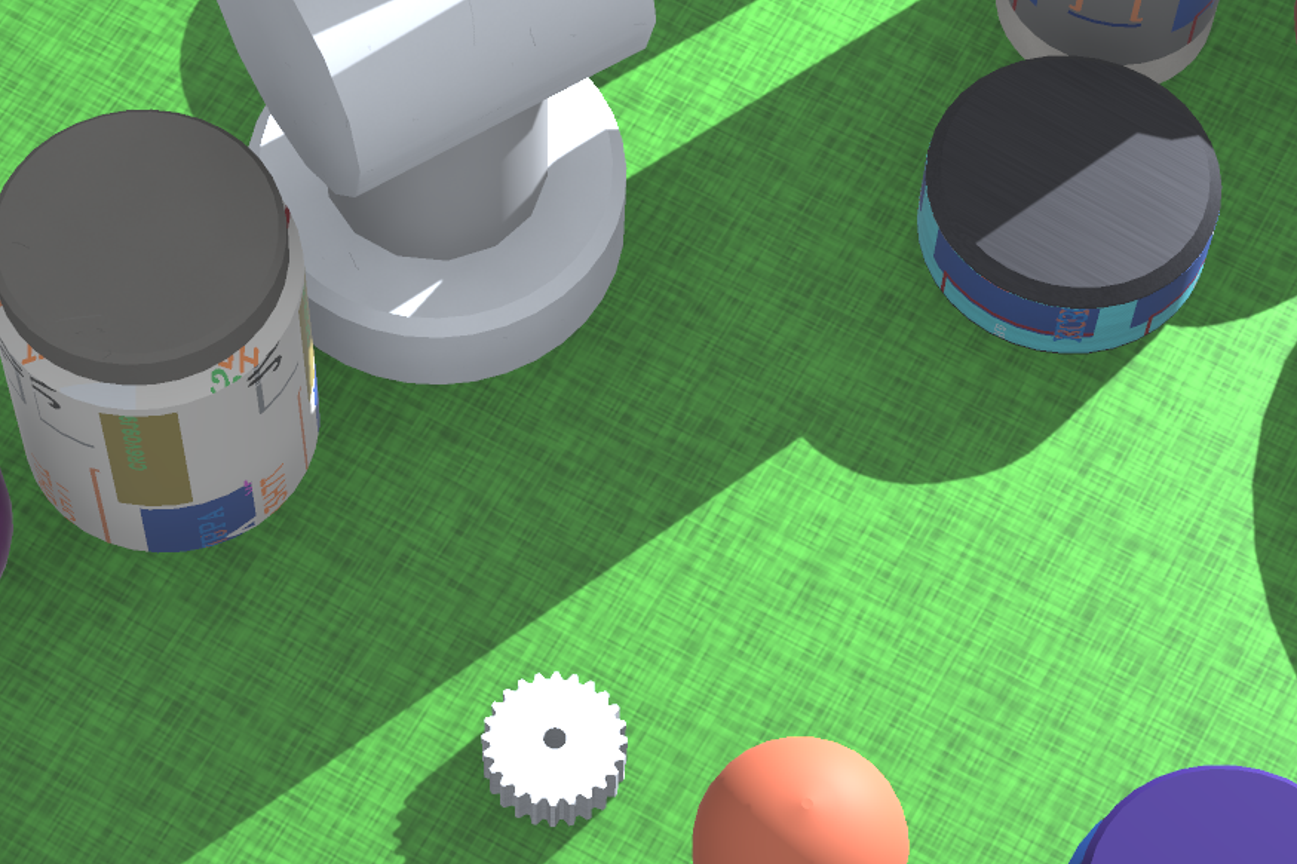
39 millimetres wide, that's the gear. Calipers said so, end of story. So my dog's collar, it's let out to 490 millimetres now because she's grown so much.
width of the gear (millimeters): 39
